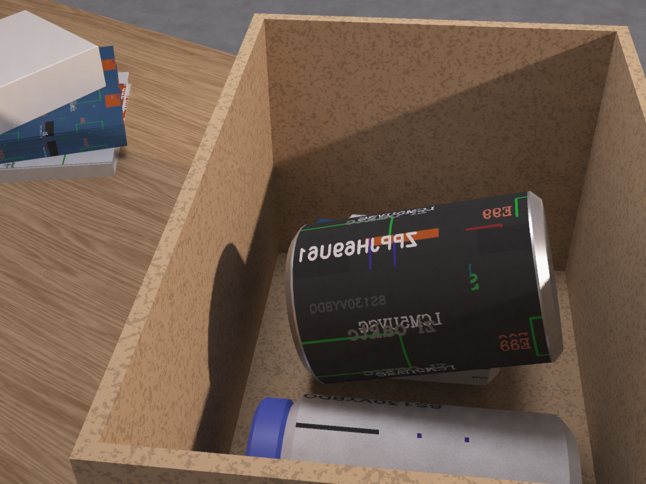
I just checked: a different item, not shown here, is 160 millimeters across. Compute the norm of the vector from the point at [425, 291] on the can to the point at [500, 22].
~186 millimeters
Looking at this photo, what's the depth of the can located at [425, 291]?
~351 millimeters
